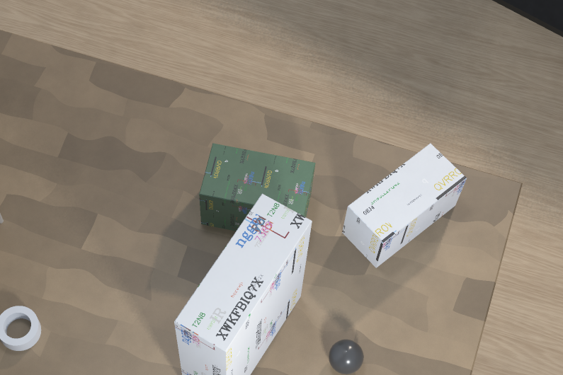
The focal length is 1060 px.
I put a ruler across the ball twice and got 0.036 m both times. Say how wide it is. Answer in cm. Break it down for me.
Physical size = 3.6 cm, as given
Answer: 3.6 cm
